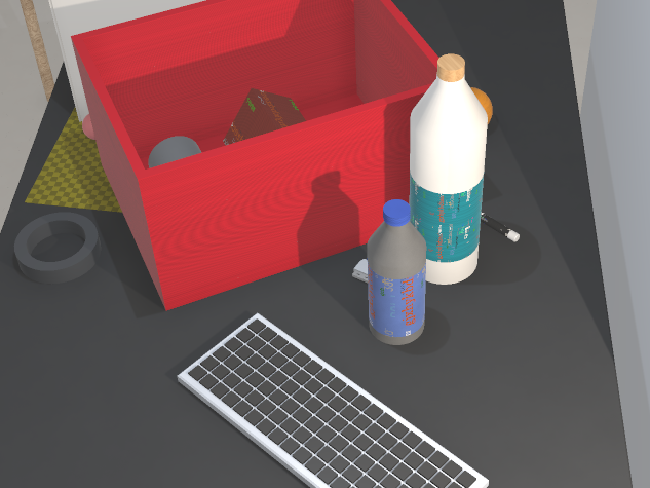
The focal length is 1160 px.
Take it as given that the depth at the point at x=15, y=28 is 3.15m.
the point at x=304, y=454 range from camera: 1.26m
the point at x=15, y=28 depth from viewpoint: 3.15m
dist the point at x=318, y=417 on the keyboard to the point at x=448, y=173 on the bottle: 0.31m
